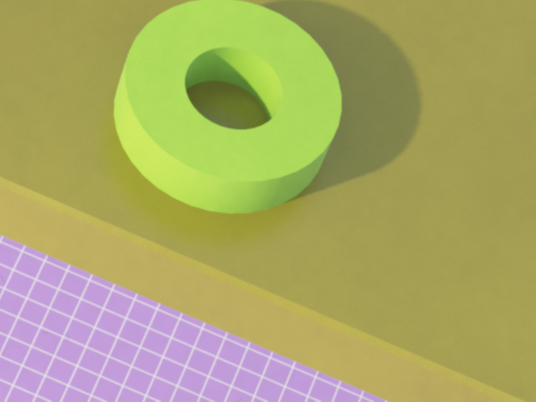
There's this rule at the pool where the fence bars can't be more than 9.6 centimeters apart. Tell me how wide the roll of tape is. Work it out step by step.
Depth: about 96.3 cm
Edges: (126, 62), (327, 149)
Size in pixels = sqrt((327 - 126)^2 + (149 - 62)^2) = 219 px
Focal length: about 3030 px
Actual size = depth * size in pixels / focal length = 96.3 * 219 / 3030 = 7.0 cm
